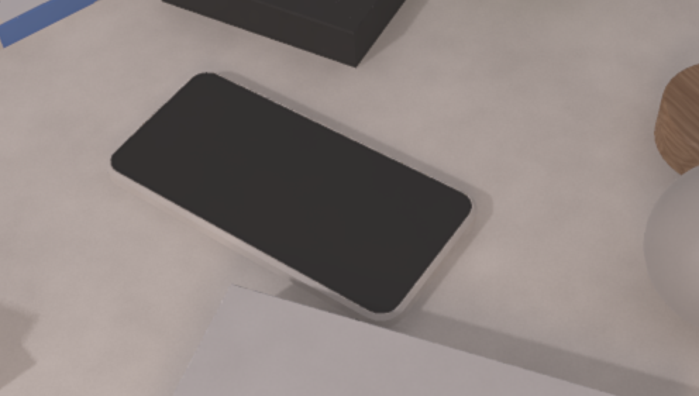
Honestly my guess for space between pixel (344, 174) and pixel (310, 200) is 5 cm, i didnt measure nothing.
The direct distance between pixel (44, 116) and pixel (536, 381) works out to 24.8 cm.
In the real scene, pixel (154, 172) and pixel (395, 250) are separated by 10.5 cm, point to point.
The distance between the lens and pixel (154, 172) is 45.4 cm.
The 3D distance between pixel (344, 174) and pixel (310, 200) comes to 1.9 cm.
